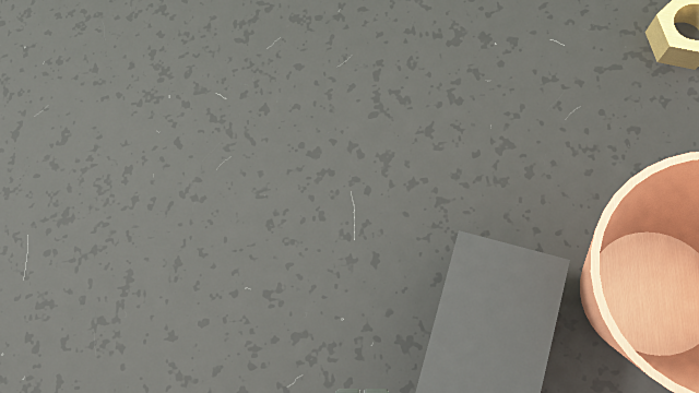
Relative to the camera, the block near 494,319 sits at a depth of 22.9 cm.
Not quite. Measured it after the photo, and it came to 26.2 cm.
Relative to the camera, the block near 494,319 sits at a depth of 26.2 cm.
